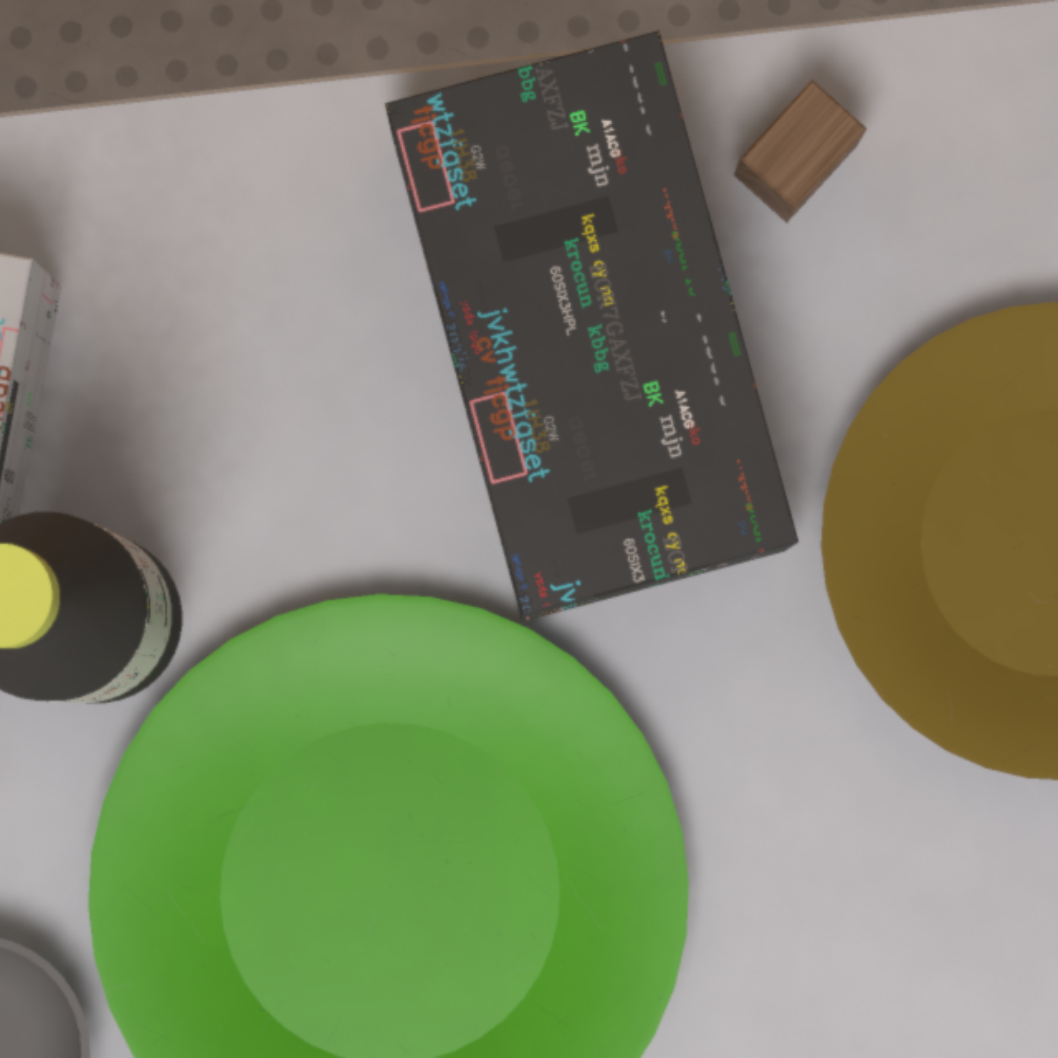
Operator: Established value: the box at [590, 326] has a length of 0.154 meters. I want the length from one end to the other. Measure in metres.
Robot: 0.154 meters
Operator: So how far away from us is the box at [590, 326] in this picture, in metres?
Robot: about 0.99 meters
